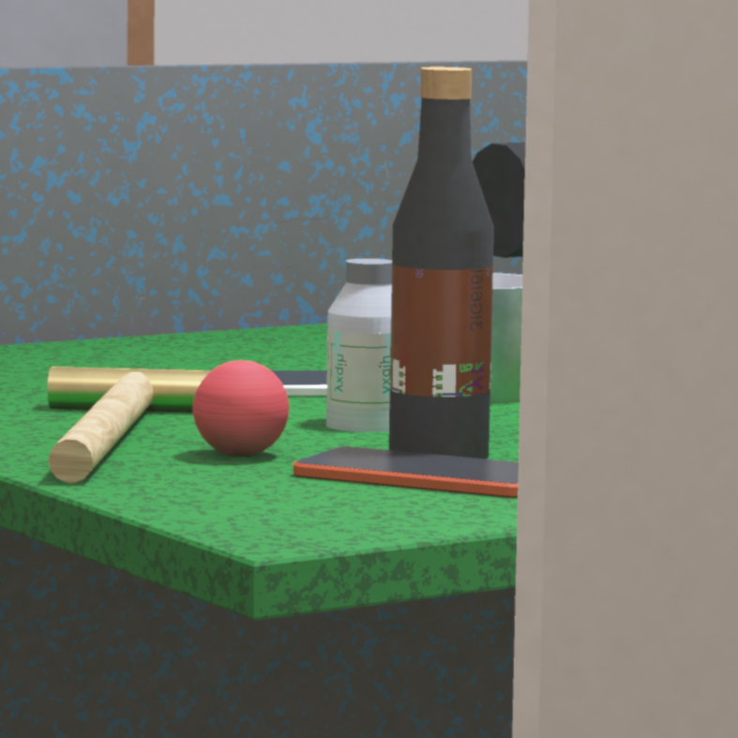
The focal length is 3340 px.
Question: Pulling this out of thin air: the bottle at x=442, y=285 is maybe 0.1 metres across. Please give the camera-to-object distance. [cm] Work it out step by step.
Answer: Physical span ≈ 5.9 cm
Edges: (392, 261), (493, 263)
Span in pixels = sqrt((493 - 392)^2 + (263 - 261)^2) = 101 px
Distance from the camera = focal length * physical span / span in pixels = 3340 * 5.9 / 101 = 195.1 cm
